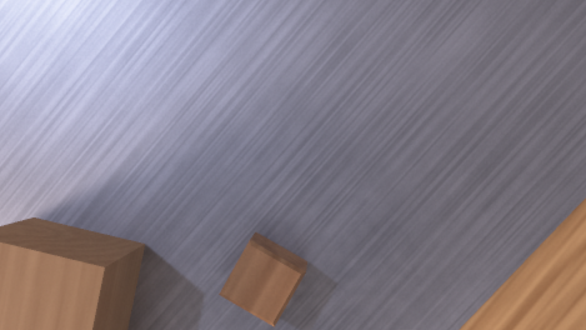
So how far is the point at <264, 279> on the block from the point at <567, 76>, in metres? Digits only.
0.132
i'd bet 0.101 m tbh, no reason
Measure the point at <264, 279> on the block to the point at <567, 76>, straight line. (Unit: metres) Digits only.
0.132
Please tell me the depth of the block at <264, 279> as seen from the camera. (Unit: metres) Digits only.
0.223
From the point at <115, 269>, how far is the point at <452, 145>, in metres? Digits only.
0.129
